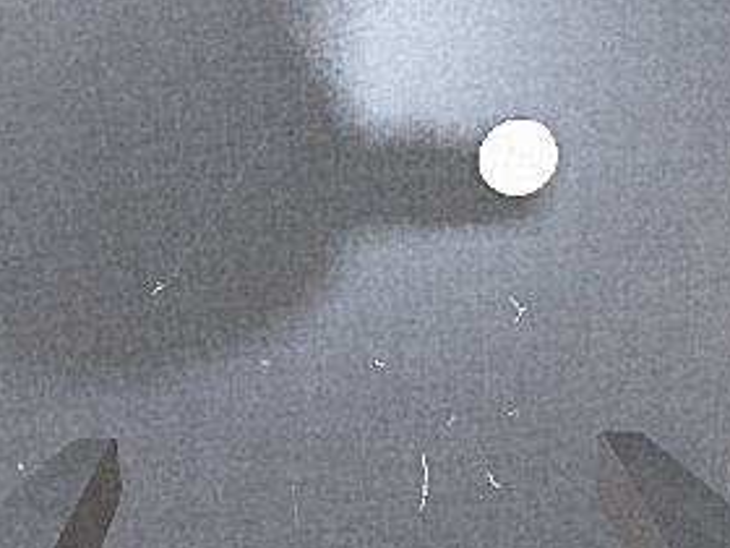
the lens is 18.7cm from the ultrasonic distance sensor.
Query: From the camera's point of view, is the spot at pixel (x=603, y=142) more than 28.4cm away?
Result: No.
